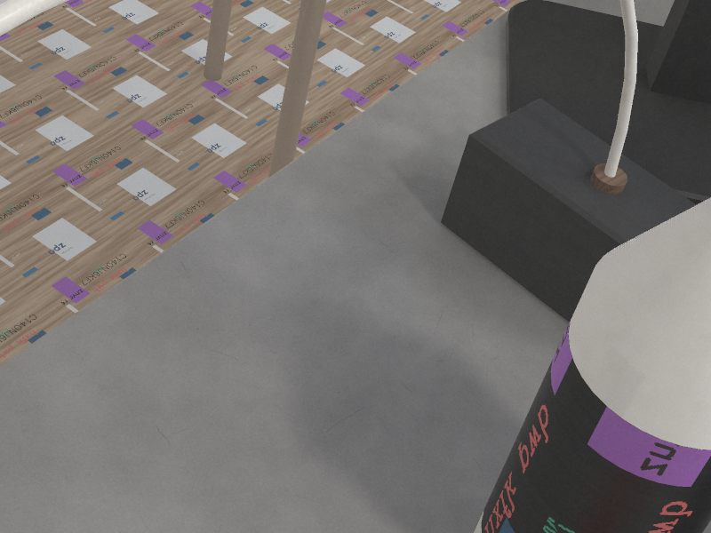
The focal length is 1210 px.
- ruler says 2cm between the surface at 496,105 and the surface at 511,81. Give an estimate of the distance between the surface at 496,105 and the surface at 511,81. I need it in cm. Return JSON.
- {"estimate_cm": 2}
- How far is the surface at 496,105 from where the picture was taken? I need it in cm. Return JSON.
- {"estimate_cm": 78.7}
